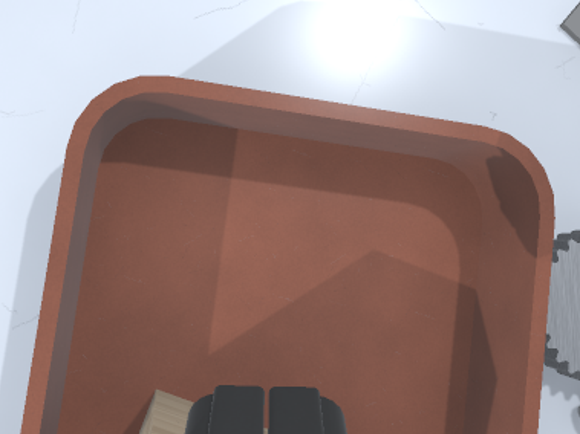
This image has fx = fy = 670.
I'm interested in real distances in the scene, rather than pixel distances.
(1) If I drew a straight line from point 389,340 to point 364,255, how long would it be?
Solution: 30 mm
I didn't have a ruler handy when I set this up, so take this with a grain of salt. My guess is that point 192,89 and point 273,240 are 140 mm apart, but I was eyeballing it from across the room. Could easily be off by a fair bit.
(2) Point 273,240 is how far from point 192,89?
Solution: 65 mm
